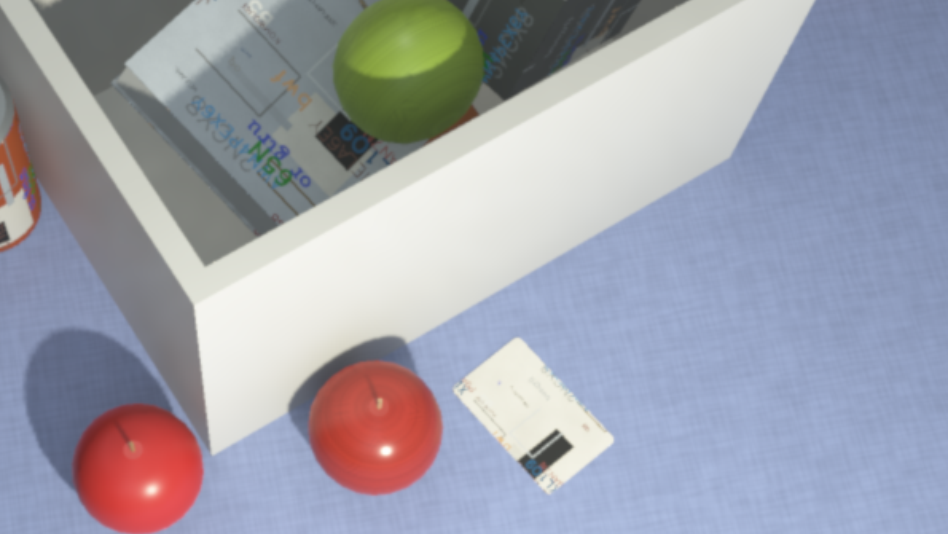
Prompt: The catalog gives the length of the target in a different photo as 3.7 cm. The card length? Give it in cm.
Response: 8.5

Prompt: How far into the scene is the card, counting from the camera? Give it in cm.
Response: 95.8

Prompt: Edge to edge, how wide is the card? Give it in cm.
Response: 5.3

